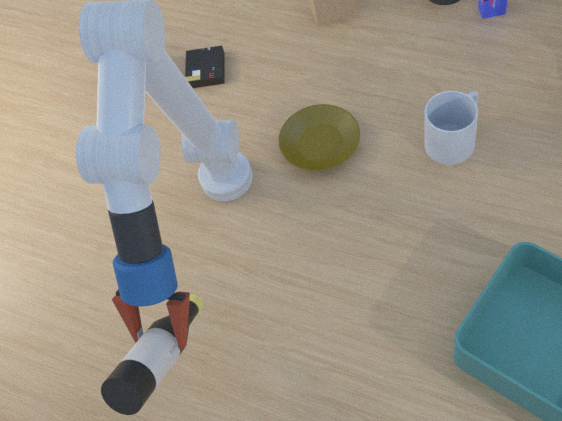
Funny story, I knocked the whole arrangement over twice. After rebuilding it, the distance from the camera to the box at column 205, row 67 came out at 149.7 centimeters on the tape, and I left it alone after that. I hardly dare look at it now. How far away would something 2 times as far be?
Going by the figure you gave, it's 299.4 centimeters.
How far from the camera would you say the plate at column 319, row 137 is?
That's 138.1 centimeters.
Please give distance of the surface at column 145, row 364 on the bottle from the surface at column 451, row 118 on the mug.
It comes to 71.7 centimeters.
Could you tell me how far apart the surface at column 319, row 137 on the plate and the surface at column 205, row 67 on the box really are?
30 centimeters
